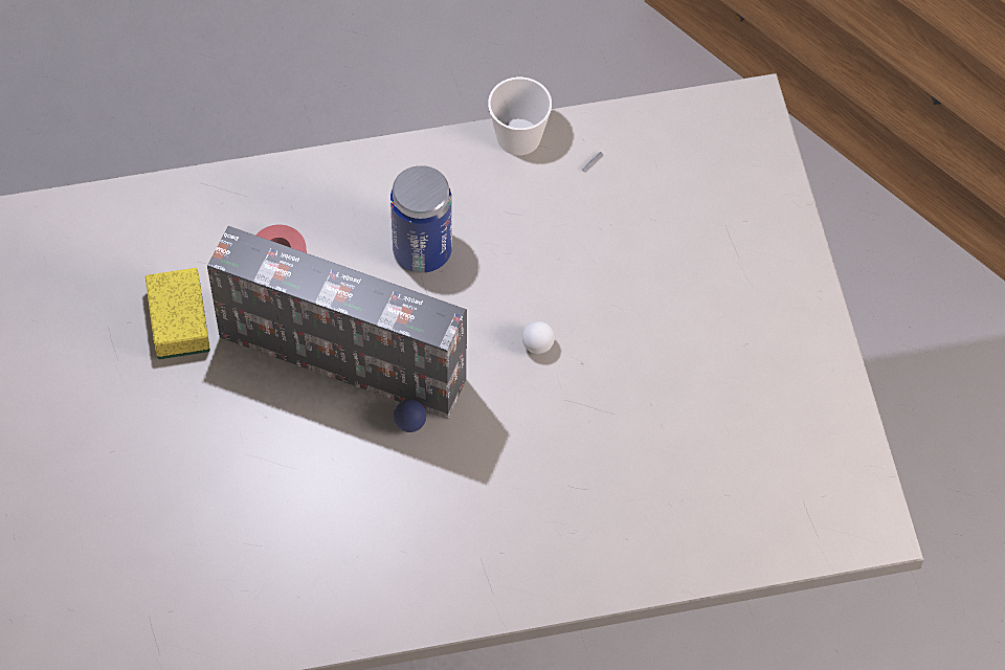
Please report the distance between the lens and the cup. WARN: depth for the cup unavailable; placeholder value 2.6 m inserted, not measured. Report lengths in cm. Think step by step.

True span ≈ 7.2 cm
Opposite edges: (491, 116), (548, 116)
Span in pixels = 548 - 491 = 57 px
Focal length ≈ 2540 px
Depth = focal length * true span / span in pixels = 2540 * 7.2 / 57 = 320.8 cm
